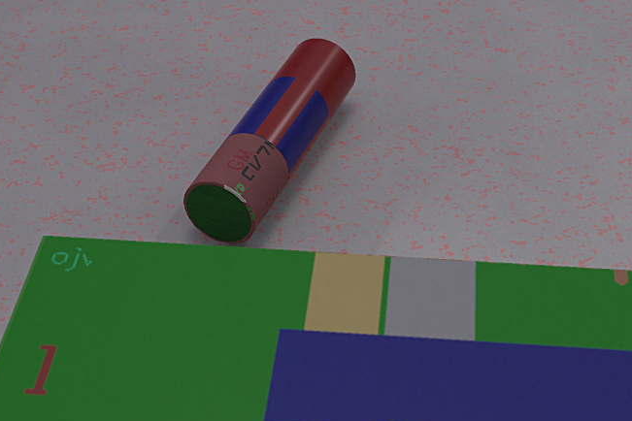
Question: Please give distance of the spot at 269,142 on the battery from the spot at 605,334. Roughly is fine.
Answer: about 6 inches

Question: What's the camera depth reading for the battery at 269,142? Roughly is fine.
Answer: about 12 inches

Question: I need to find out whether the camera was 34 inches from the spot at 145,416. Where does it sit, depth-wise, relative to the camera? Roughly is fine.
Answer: about 6 inches

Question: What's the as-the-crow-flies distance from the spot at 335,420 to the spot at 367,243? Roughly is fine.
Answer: about 6 inches

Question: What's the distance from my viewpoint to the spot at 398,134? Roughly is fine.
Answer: about 13 inches

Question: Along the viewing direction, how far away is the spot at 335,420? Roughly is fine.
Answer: about 6 inches

